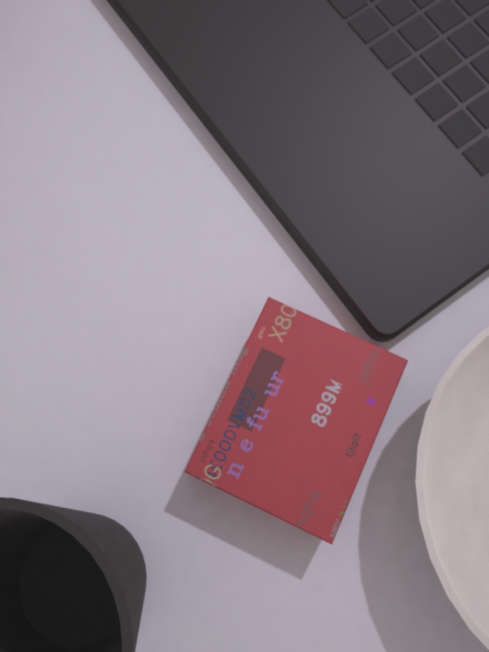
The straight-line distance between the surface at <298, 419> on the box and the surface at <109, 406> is 9 cm.
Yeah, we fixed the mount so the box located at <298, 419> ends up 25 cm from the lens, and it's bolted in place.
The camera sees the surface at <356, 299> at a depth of 28 cm.
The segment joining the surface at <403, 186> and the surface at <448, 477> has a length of 14 cm.
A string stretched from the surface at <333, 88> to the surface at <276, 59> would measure 3 cm.
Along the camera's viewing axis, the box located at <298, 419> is 25 cm out.
